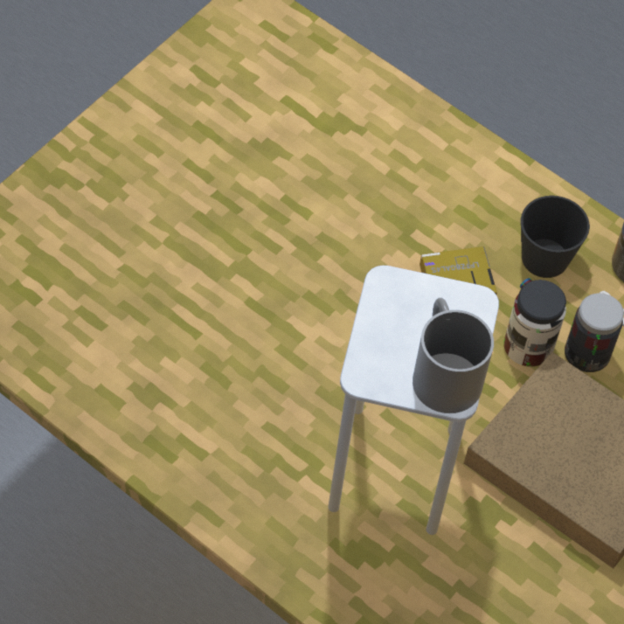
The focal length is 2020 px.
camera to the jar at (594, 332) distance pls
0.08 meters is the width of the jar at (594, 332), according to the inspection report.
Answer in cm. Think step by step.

Physical size ≈ 8.0 cm, as given
Opposite edges: (571, 325), (616, 340)
Apparent size = √((616 − 571)² + (340 − 325)²) = 47 px
Depth = focal length × physical size / apparent size = 2020 × 8.0 / 47 = 343.8 cm
